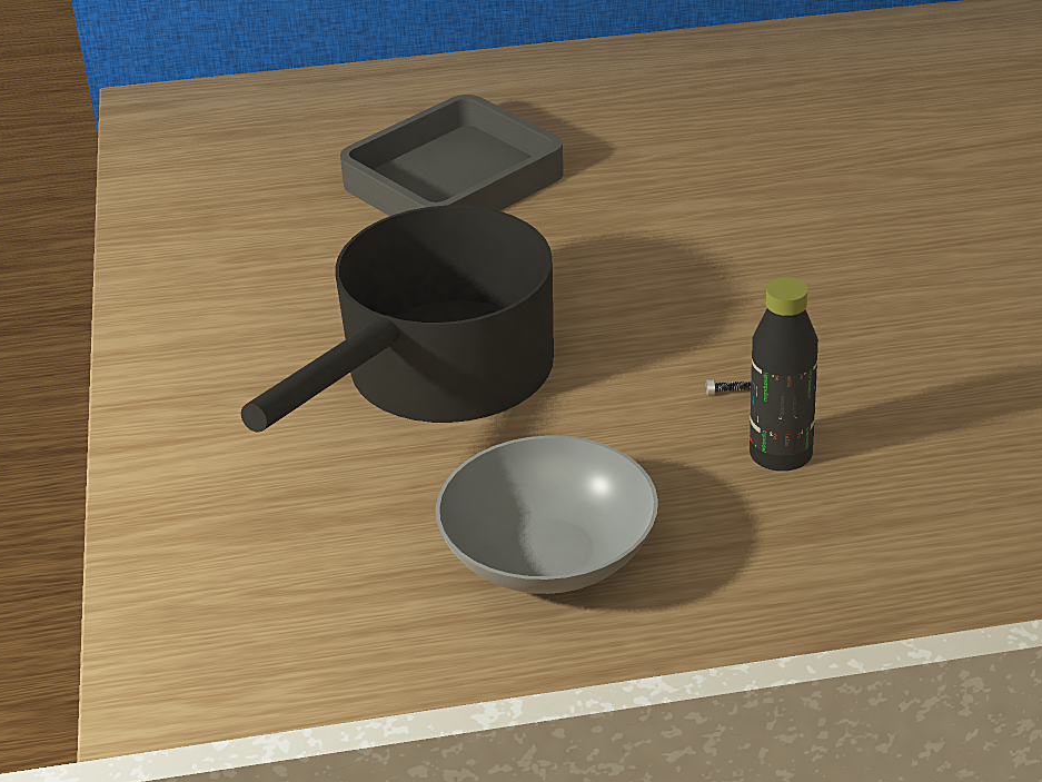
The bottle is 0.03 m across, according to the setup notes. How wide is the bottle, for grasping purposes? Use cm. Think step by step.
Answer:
True span ≈ 3.0 cm (given)
No estimate is needed, so the answer is 3.0 cm.
